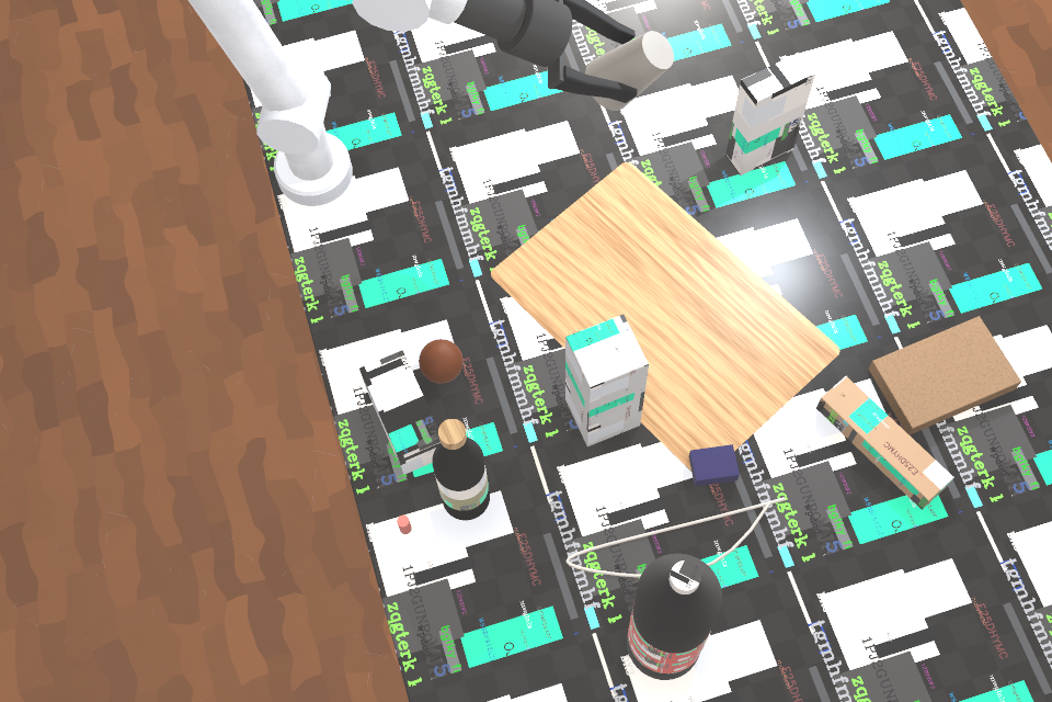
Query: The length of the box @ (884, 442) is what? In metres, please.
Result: About 0.18 metres.
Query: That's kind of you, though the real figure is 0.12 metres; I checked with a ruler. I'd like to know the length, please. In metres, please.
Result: 0.12 metres.
